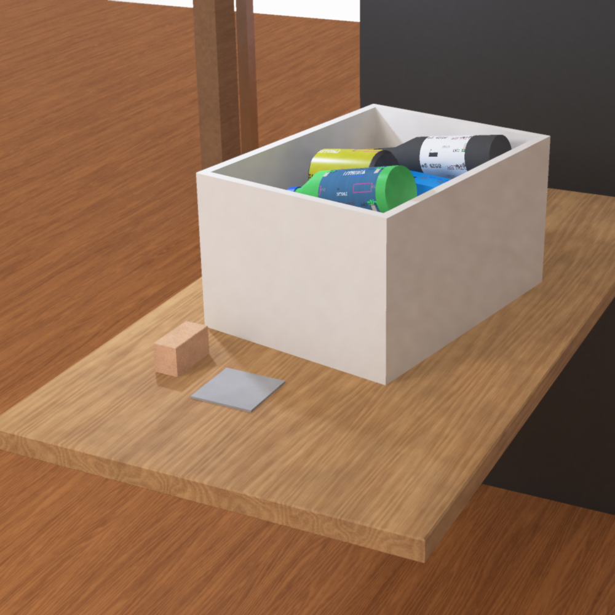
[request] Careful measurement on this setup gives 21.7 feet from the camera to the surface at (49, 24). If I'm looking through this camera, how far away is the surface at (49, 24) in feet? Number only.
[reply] 21.7
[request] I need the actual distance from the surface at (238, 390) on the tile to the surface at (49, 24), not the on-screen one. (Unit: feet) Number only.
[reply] 17.6
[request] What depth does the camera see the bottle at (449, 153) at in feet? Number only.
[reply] 6
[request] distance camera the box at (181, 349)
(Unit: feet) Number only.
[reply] 5.4
